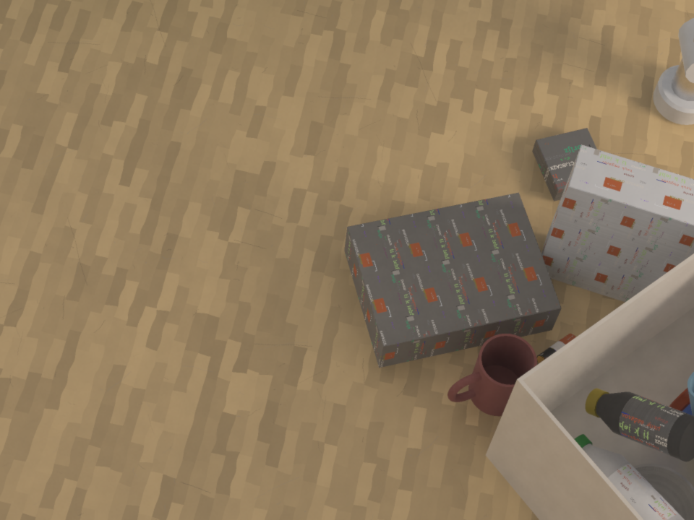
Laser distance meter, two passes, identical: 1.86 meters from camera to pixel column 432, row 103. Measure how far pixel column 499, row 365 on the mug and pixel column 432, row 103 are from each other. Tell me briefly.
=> From pixel column 499, row 365 on the mug to pixel column 432, row 103 it is 0.38 meters.
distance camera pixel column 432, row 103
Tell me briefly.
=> Pixel column 432, row 103 sits 1.86 meters from the camera.
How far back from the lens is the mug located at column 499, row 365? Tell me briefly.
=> The distance between the lens and the mug located at column 499, row 365 is 1.68 meters.
